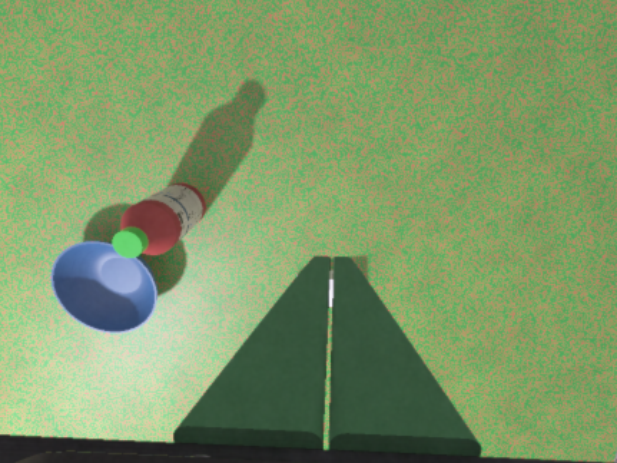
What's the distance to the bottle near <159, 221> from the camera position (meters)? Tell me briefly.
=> The z-distance from the camera to the bottle near <159, 221> is 0.395 m.
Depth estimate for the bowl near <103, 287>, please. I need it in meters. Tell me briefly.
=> Measured from the camera, the bowl near <103, 287> is 0.557 m away.
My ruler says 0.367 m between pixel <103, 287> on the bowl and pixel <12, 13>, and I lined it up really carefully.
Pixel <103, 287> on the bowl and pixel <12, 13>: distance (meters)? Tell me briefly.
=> A straight line from pixel <103, 287> on the bowl to pixel <12, 13> would be 0.367 m long.
